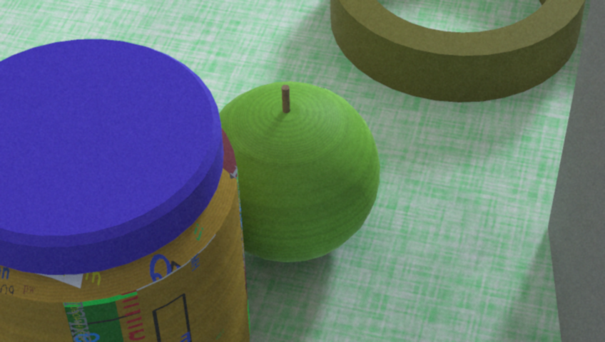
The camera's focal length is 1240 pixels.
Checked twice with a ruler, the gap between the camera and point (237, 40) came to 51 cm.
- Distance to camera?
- 51 cm
